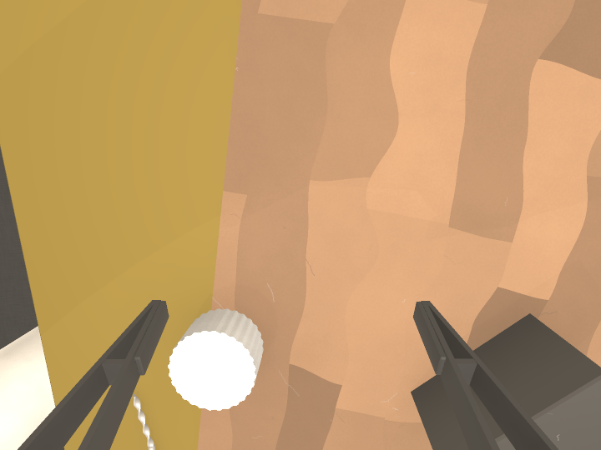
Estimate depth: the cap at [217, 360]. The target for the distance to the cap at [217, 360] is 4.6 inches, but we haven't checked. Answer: 6.1 inches
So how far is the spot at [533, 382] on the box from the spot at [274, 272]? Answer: 4.3 inches
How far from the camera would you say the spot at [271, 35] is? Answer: 5.9 inches
